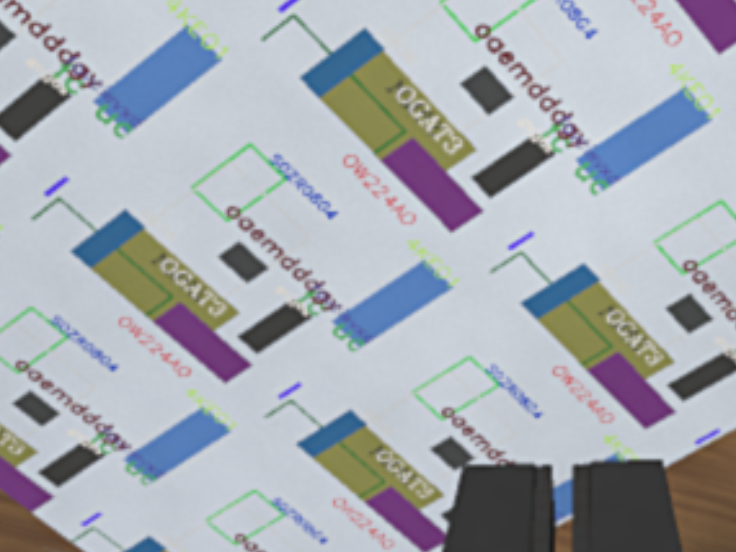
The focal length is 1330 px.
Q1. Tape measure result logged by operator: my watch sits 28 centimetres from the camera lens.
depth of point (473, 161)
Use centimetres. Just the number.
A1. 21.6

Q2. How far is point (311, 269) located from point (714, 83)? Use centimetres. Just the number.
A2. 7.6

